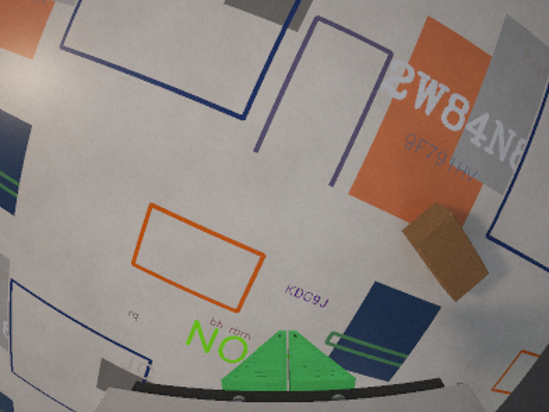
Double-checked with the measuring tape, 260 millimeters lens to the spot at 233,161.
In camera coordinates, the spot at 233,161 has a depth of 260 millimeters.
